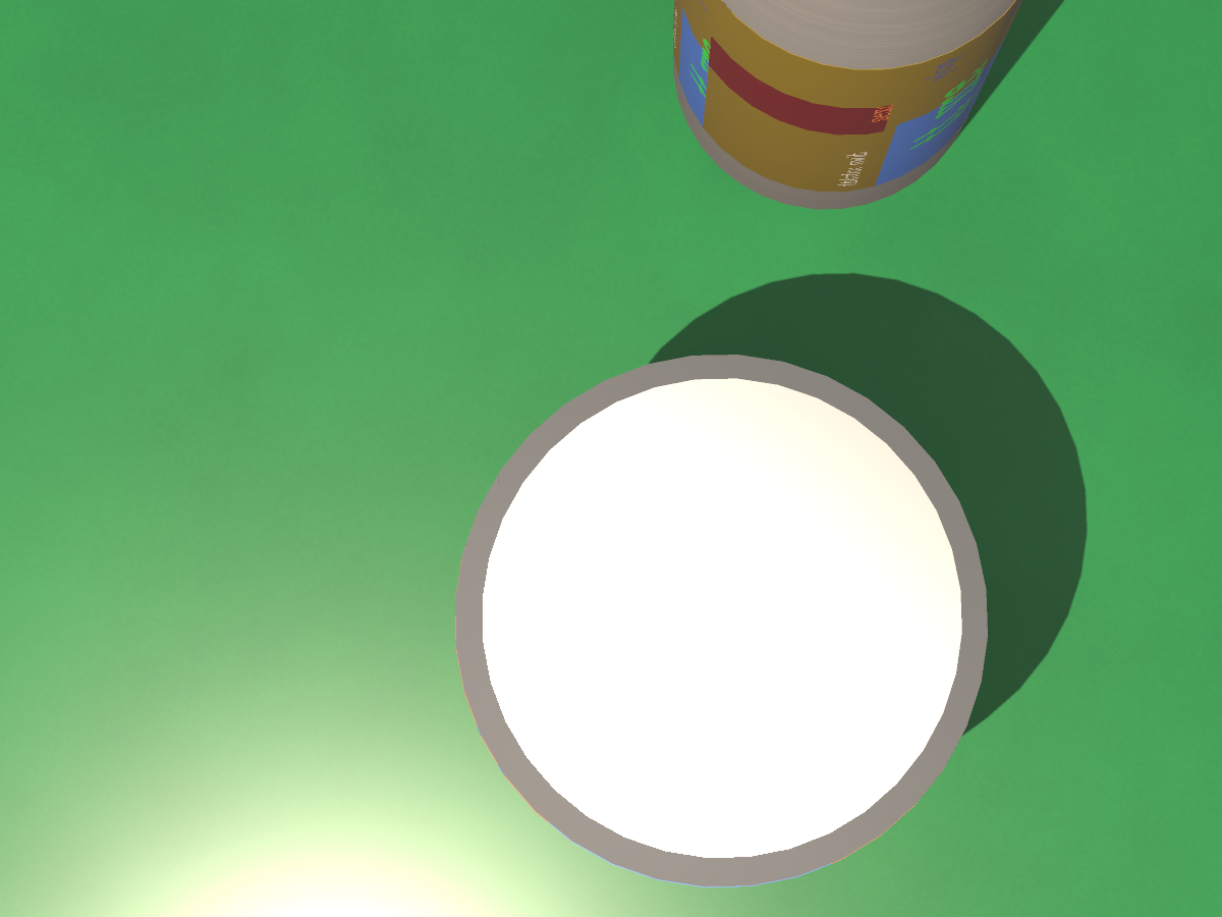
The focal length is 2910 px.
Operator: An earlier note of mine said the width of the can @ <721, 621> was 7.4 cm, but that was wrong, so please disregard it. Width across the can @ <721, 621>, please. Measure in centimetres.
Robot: 7.3 cm
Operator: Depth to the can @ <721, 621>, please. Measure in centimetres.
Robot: 39.9 cm
